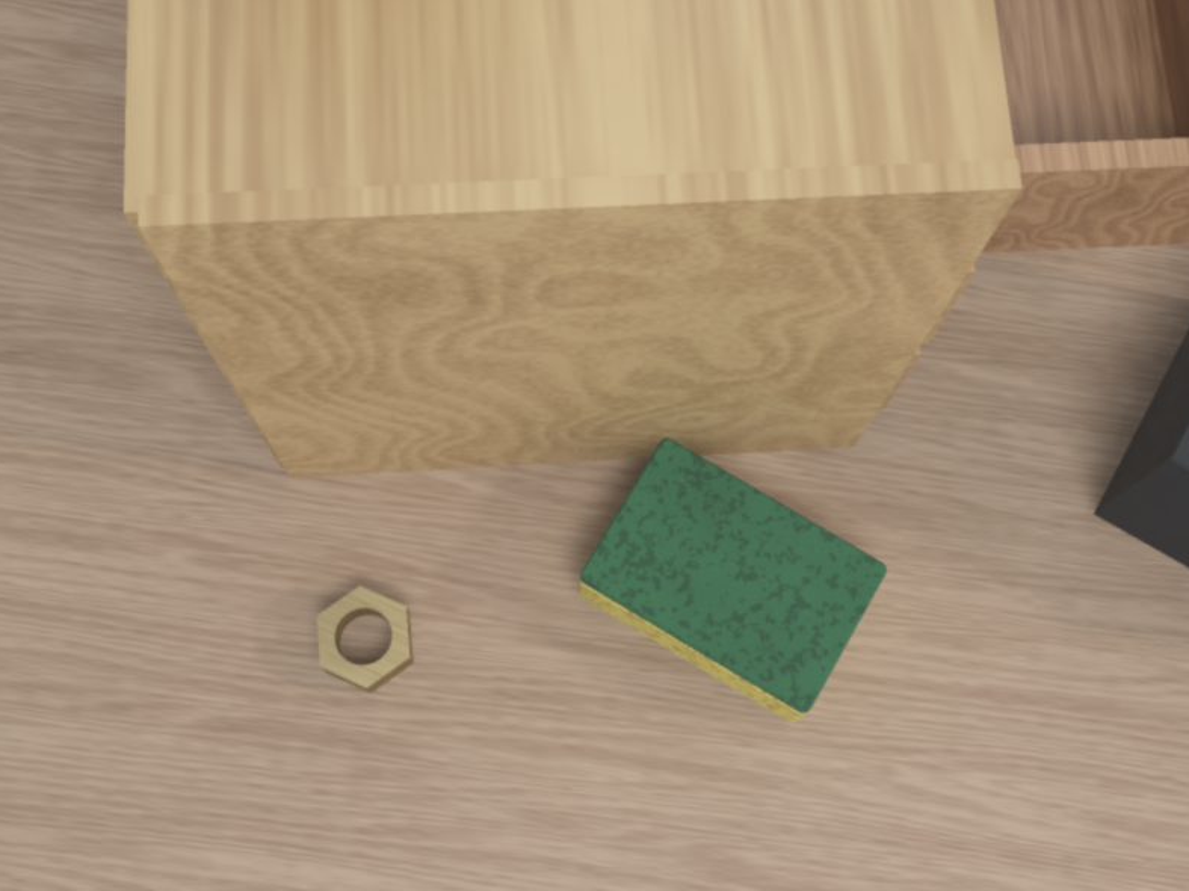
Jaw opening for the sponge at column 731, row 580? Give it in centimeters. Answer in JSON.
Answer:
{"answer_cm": 6.5}
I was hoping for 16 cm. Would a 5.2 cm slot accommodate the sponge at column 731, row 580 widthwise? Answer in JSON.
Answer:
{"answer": false}
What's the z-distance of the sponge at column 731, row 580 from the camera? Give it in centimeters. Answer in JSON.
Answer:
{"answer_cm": 64.3}
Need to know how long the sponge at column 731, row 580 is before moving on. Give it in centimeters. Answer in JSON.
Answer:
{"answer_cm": 9.4}
